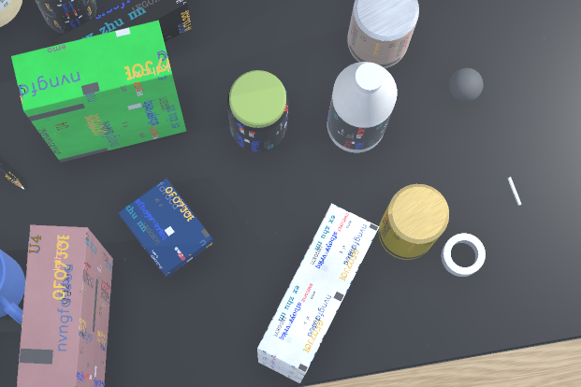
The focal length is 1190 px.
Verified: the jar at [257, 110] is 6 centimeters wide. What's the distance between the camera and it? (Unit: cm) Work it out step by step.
True size = 6.0 cm, as given
Edge pixels: (228, 111), (287, 111)
Size in the image = 287 − 228 = 59 px
Depth = focal length × true size / size in the image = 1190 × 6.0 / 59 = 121.0 cm
